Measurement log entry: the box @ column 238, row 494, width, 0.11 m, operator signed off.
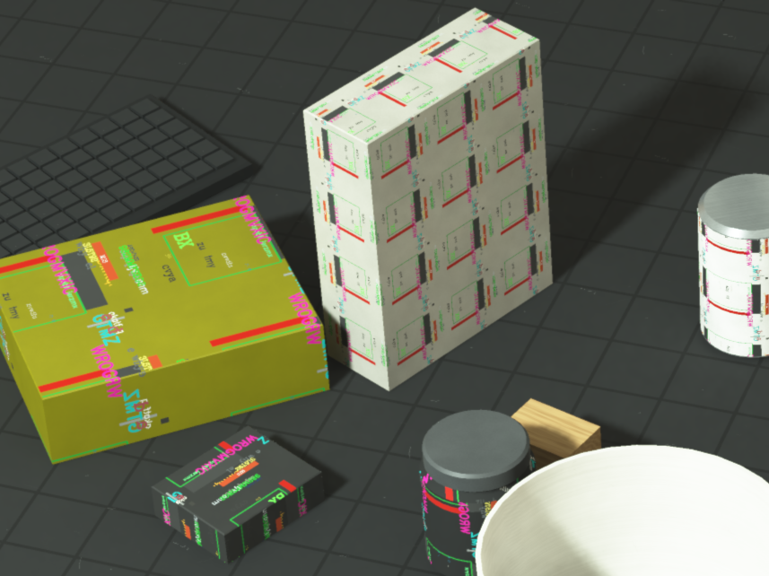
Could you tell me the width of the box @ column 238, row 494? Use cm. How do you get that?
True size = 11.0 cm (from the question)
There's nothing to calculate: the width is 11.0 cm.
